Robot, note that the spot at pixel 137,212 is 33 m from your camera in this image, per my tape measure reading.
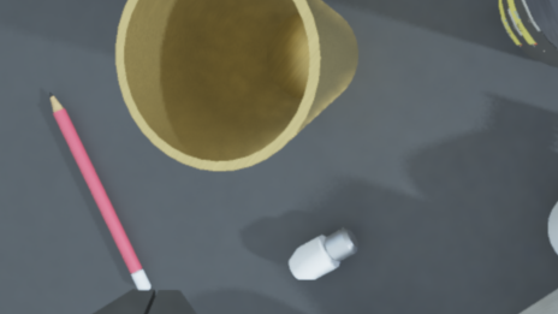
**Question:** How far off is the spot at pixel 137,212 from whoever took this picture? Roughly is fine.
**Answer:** I think there's been a mix-up: it looks like 33 centimetres, not 33 m.

